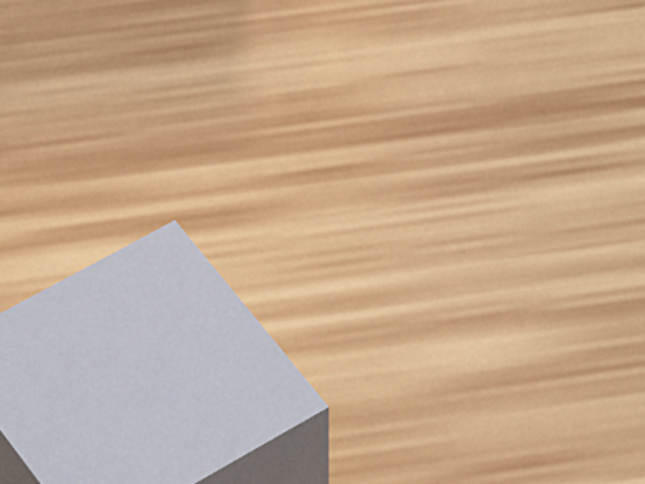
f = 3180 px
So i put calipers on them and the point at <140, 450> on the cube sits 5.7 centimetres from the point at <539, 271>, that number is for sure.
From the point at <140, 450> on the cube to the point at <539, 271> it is 5.7 centimetres.
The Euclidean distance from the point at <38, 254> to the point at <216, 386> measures 4.4 centimetres.
